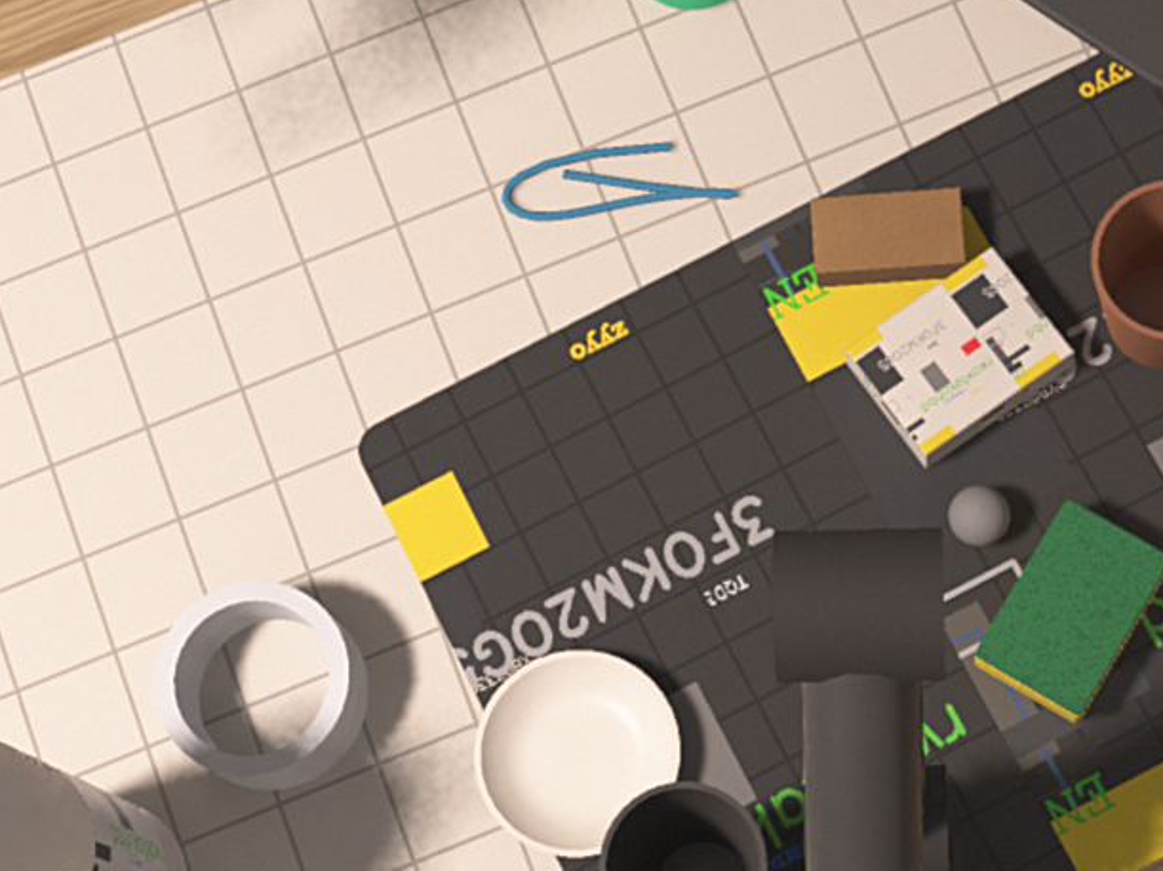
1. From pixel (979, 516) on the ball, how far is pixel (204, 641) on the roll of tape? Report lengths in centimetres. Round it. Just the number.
39
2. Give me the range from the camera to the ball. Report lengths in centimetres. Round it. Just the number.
136
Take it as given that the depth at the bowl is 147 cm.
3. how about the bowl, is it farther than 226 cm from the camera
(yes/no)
no
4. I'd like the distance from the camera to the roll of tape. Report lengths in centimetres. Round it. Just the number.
148
